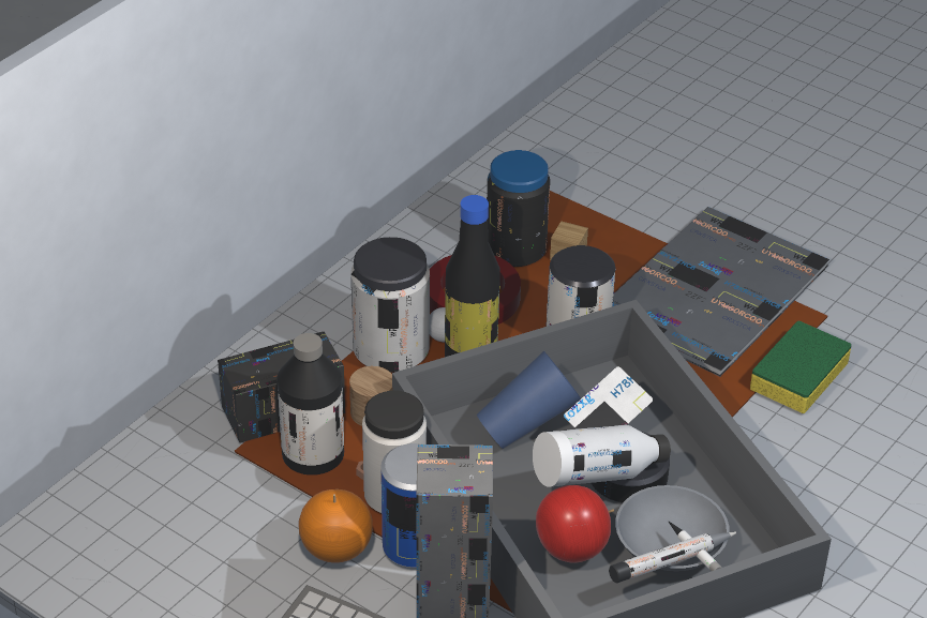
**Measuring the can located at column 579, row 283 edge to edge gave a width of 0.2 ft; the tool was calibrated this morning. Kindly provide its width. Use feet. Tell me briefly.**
0.2 ft wide.

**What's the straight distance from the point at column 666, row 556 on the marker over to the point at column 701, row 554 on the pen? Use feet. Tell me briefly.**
0.1 ft

